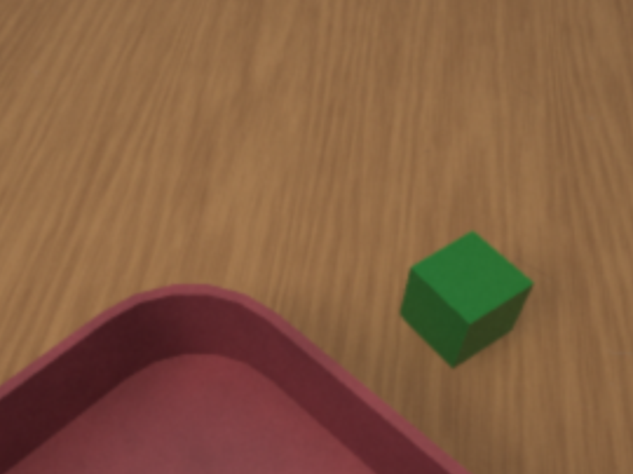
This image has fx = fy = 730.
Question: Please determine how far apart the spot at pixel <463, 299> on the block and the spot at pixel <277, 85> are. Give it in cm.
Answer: 19

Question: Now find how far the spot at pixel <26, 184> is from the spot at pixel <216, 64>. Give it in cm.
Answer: 13.4

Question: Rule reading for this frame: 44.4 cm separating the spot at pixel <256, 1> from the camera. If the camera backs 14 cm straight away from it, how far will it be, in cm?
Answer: 58.4

